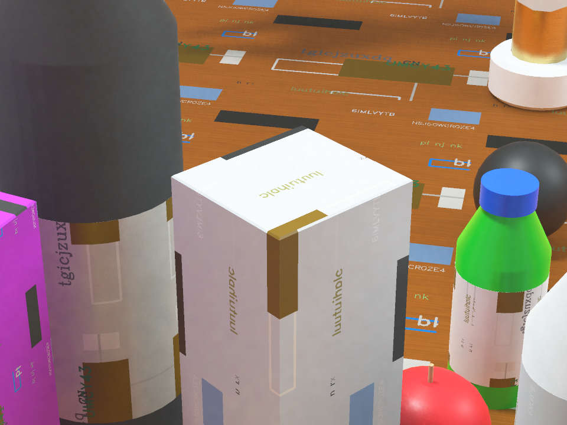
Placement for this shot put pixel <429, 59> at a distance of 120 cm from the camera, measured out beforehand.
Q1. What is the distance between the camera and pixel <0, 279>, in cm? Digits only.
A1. 54

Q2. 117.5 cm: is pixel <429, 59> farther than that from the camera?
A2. yep

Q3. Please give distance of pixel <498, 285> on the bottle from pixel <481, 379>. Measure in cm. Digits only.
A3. 6.4

